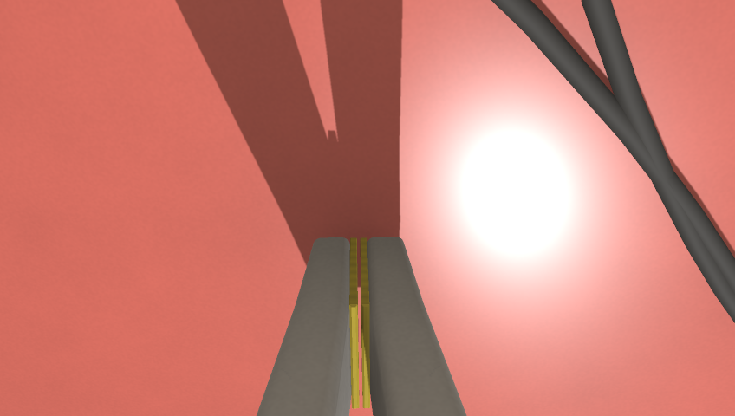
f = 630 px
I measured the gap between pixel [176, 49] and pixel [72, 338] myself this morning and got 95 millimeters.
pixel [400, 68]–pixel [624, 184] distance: 55 millimeters
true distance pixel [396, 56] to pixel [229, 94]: 35 millimeters
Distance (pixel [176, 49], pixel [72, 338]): 95 millimeters
